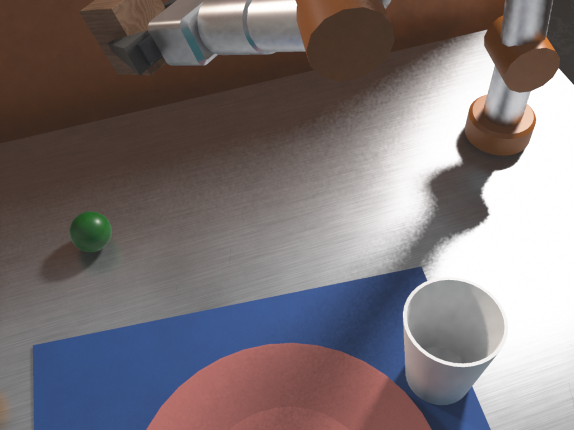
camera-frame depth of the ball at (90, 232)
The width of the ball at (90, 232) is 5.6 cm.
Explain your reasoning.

True size ≈ 5.6 cm (from the question)
Edge pixels: (69, 232), (111, 232)
Size in the image = 111 − 69 = 42 px
Focal length ≈ 730 px
Depth = focal length × true size ÷ size in the image = 730 × 5.6 ÷ 42 = 97.3 cm
